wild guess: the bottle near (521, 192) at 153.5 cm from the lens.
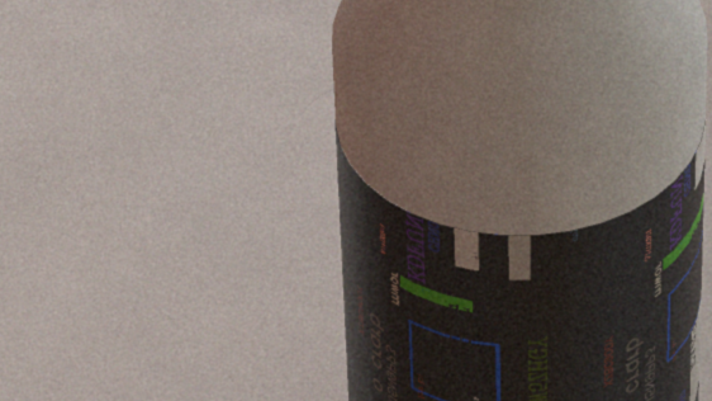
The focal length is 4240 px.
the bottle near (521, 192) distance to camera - 70.3 cm.
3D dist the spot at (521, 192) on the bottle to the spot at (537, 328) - 3.1 cm.
